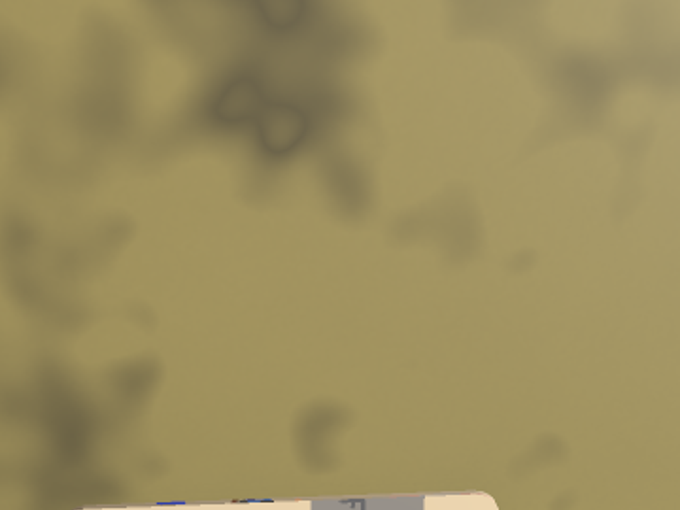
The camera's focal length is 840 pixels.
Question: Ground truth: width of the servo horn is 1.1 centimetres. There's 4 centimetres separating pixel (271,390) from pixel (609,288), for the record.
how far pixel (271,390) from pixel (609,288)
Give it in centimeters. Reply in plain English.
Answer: The stated value is 4 cm.

